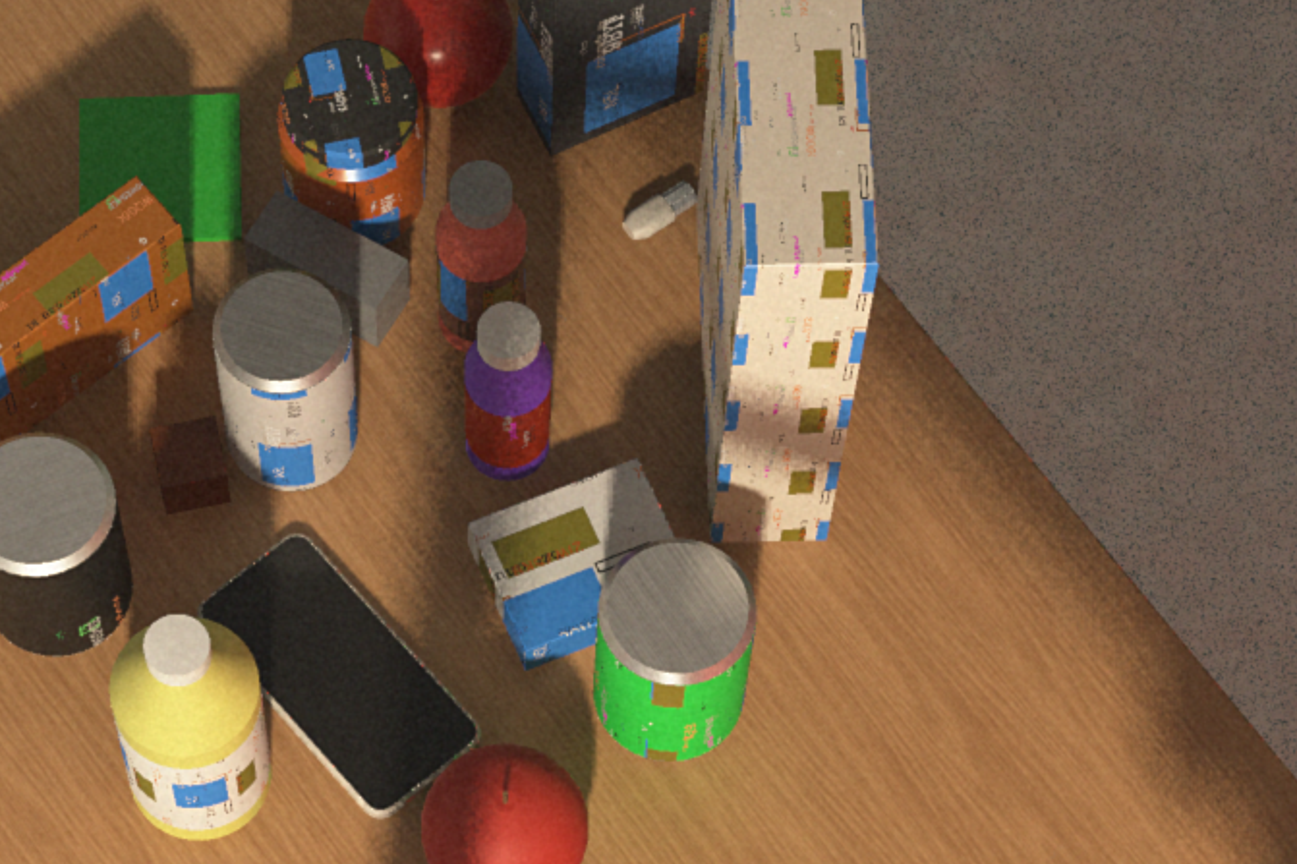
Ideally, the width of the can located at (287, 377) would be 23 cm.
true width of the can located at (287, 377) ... 6 cm
